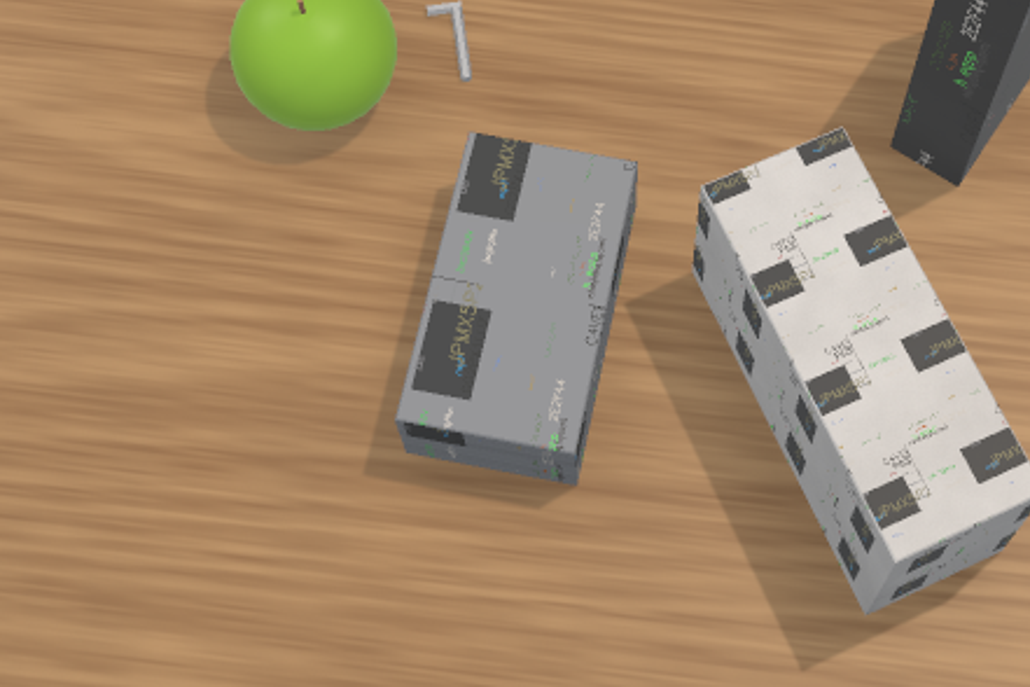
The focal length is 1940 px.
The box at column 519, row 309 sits 84 centimeters from the camera.
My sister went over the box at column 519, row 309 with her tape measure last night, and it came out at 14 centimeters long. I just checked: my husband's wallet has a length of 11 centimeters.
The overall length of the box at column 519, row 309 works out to 14 centimeters.
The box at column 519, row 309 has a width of 8 centimeters.
